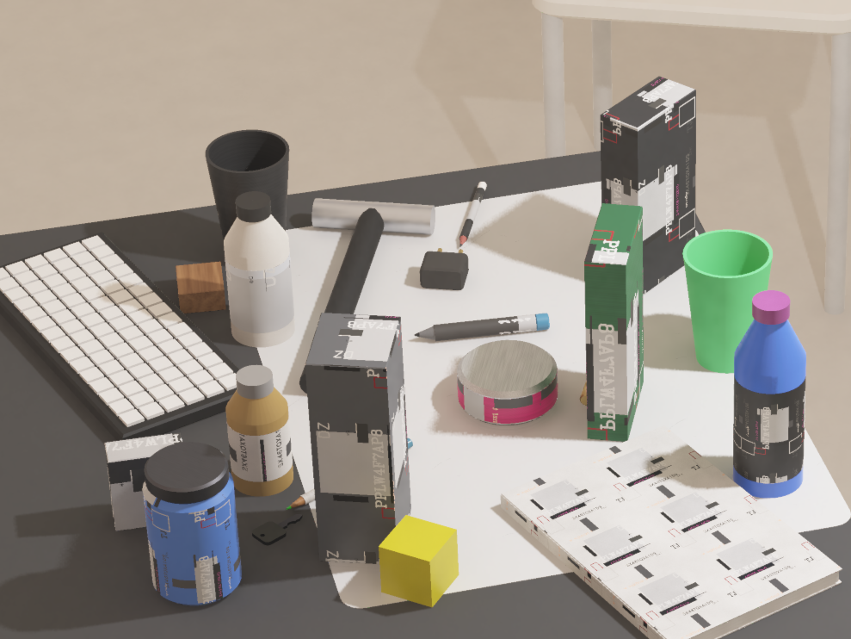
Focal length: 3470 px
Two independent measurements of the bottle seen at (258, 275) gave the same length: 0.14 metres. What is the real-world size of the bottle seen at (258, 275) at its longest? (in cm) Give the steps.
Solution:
Real size = 14.0 cm (as stated)
So the length is 14.0 cm.
